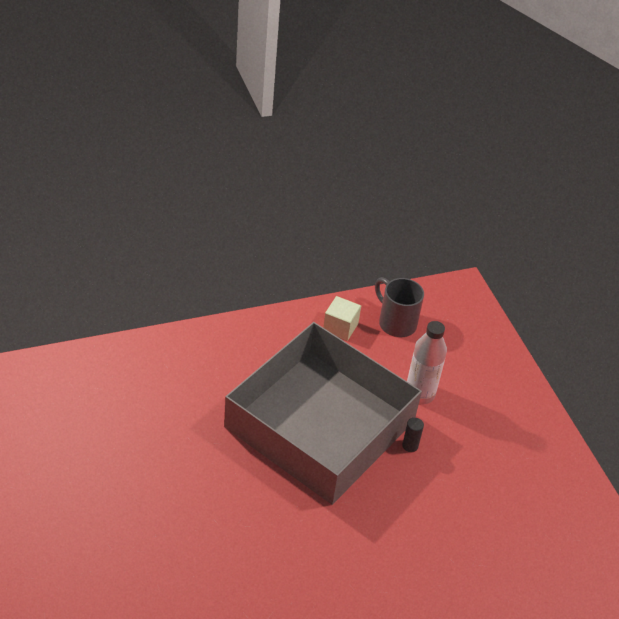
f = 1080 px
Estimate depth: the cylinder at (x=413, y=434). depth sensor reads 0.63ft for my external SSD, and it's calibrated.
Estimated at 5.9ft.
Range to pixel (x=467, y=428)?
The camera is 6.1ft from pixel (x=467, y=428).
